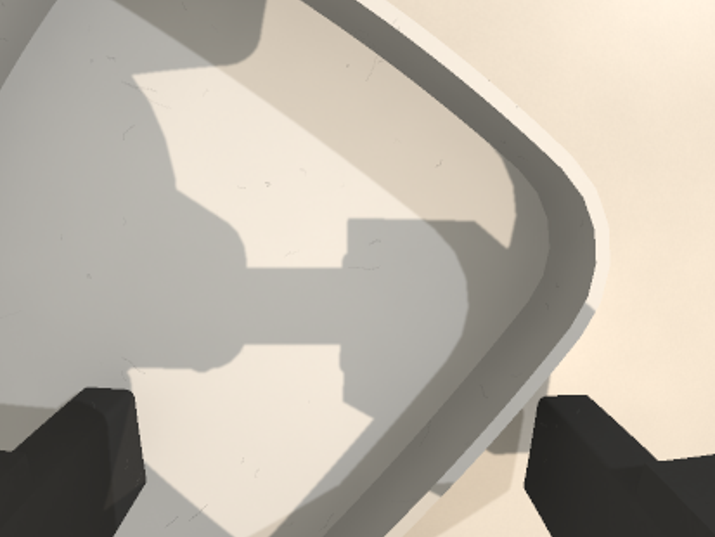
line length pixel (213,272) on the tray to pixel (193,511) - 5.4 cm.
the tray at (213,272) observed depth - 9.5 cm.
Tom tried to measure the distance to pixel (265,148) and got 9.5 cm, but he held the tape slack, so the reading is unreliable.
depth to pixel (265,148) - 9.2 cm.
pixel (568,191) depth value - 8.1 cm.
